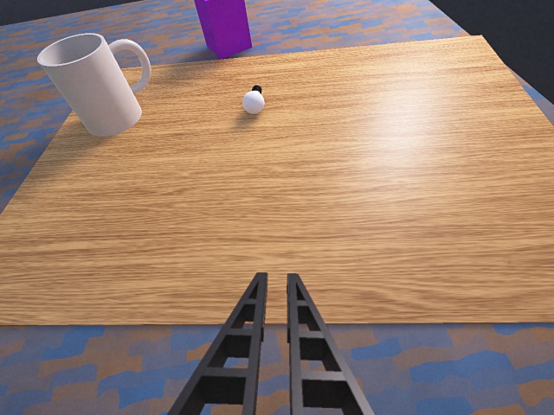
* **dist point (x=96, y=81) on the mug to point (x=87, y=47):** 63 mm
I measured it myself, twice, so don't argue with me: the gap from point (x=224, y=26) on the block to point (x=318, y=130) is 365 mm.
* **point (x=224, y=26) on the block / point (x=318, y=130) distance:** 365 mm
